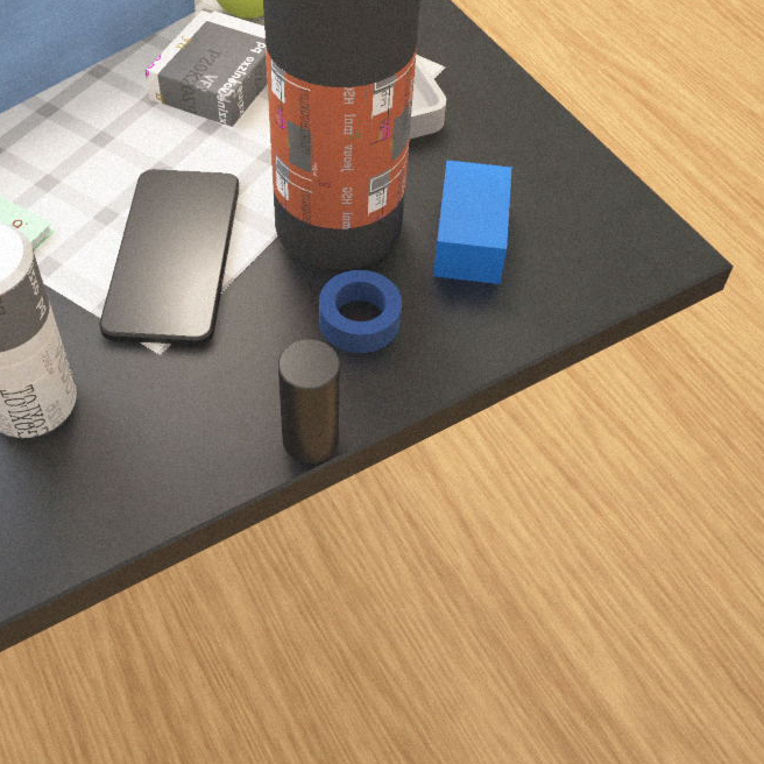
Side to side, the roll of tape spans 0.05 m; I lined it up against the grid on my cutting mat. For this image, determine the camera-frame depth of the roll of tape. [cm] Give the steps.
Actual size ~ 5.0 cm (your figure)
Edges: (319, 311), (400, 311)
Apparent size = 400 - 319 = 81 px
Focal length ~ 1060 px
Distance from the camera = focal length * actual size / apparent size = 1060 * 5.0 / 81 = 65.4 cm
